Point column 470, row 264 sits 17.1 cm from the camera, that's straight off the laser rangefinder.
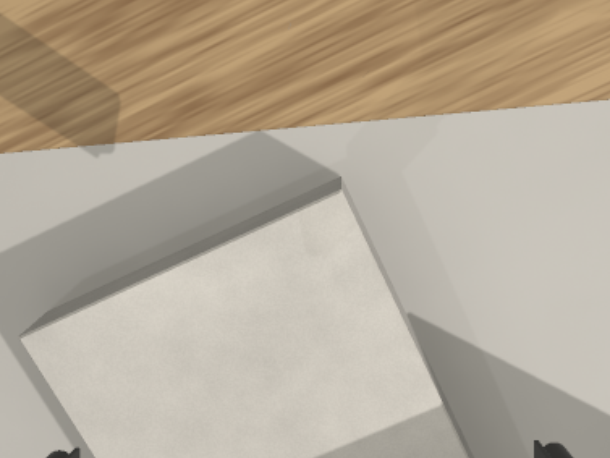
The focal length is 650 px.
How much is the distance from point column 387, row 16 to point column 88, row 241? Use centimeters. 9.6
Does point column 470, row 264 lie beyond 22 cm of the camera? nope
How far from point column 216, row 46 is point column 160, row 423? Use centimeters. 9.5
